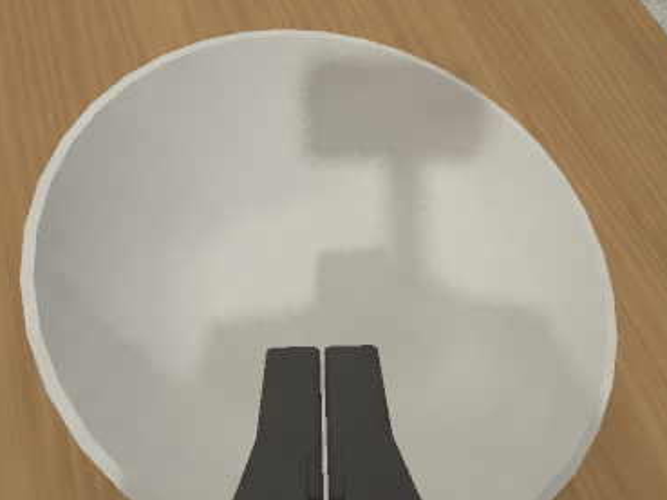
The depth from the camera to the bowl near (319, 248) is 7.9 inches.
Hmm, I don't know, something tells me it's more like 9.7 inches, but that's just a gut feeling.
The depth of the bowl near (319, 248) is 7.9 inches.
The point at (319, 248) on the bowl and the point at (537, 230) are 3 inches apart.
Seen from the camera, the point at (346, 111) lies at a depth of 8.3 inches.
